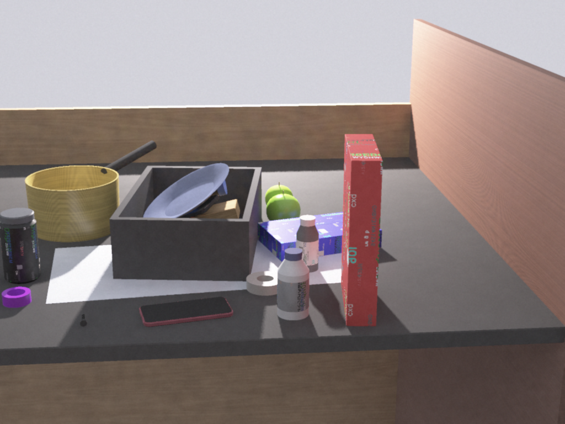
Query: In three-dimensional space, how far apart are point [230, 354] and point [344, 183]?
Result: 0.37m
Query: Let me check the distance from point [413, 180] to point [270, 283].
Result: 0.83m
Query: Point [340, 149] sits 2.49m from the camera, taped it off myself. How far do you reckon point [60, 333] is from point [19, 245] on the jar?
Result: 0.25m
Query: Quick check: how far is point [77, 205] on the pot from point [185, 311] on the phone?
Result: 0.46m
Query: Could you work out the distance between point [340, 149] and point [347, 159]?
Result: 1.04m
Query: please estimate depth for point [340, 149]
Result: 2.49m
